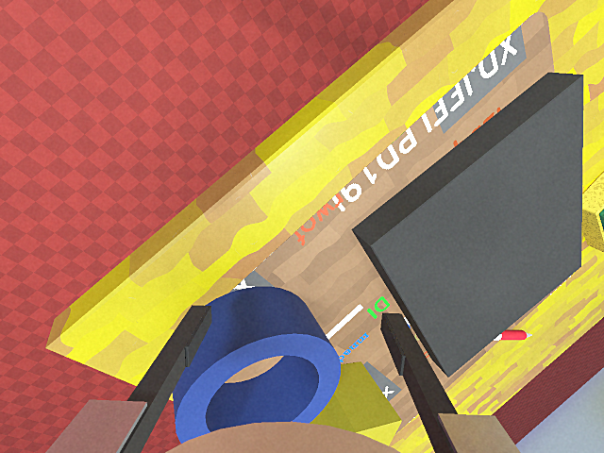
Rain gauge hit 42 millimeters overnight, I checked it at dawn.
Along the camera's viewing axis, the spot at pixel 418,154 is 237 millimeters out.
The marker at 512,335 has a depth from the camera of 409 millimeters.
